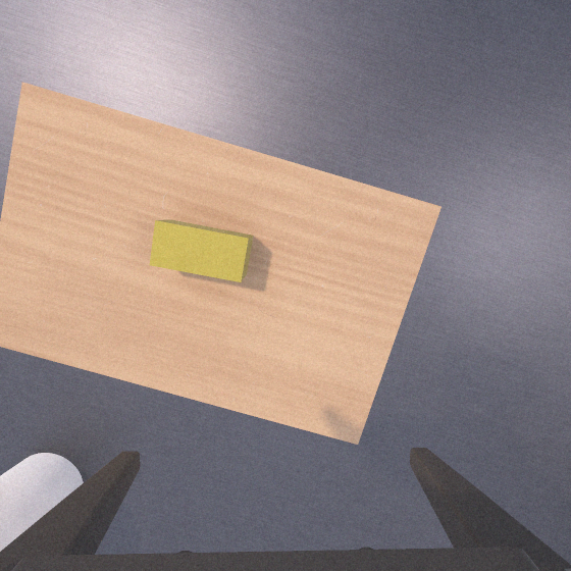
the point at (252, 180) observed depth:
0.306 m
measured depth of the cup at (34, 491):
0.301 m
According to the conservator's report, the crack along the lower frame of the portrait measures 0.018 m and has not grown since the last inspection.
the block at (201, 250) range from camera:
0.279 m
